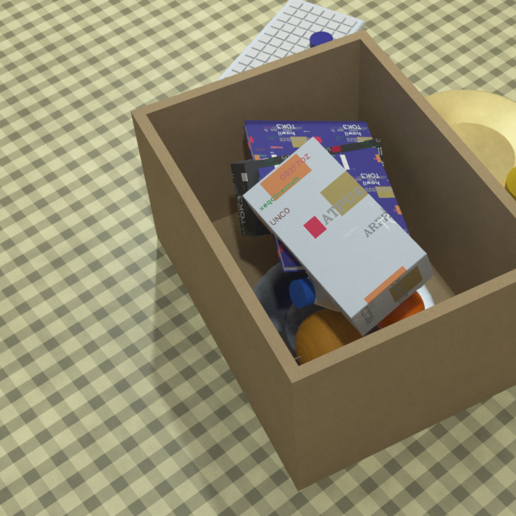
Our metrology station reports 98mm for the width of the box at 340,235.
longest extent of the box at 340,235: 192mm
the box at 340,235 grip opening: 98mm
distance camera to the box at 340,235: 986mm
